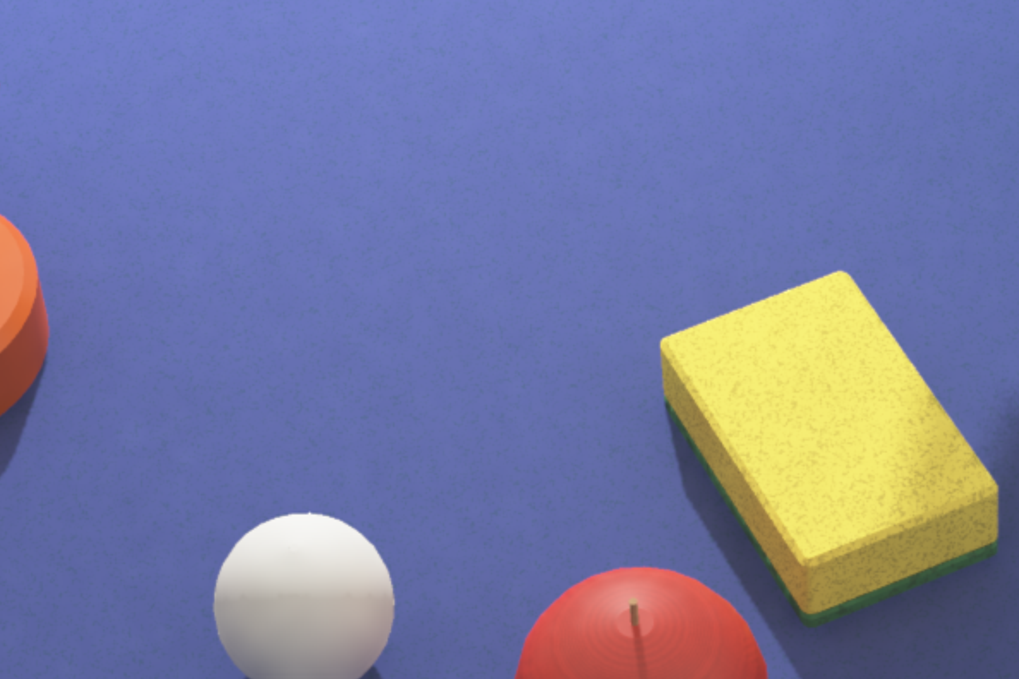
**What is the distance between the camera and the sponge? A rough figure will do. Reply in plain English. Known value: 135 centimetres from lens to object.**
135 centimetres from the camera.

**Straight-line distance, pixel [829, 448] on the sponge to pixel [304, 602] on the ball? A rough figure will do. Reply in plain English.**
I get 18 centimetres.

